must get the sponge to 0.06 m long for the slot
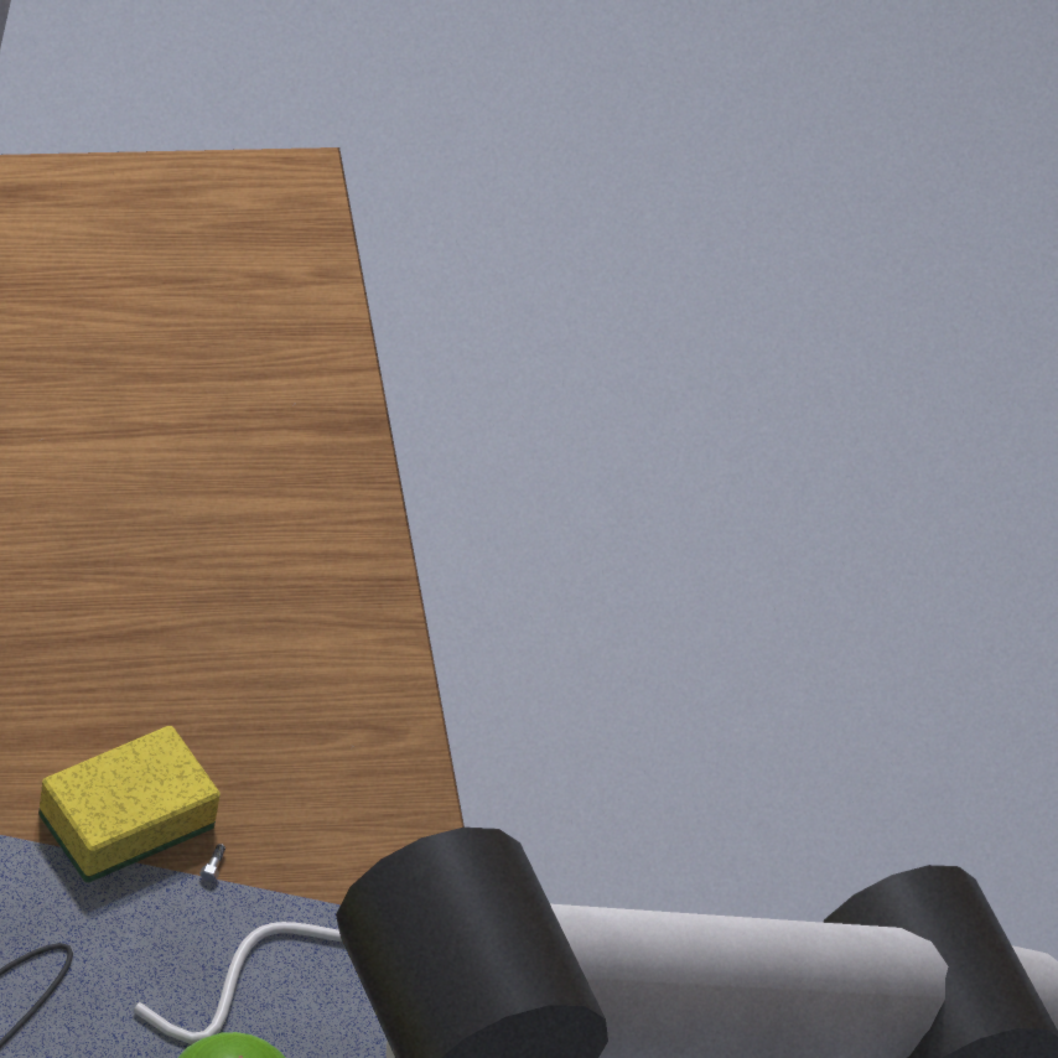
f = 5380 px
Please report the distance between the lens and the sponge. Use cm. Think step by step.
Real size ≈ 9.5 cm
Edges: (53, 836), (203, 770)
Apparent size = √((203 - 53)² + (836 - 770)²) = 164 px
Depth = focal length · real size / apparent size = 5380 · 9.5 / 164 = 311.6 cm
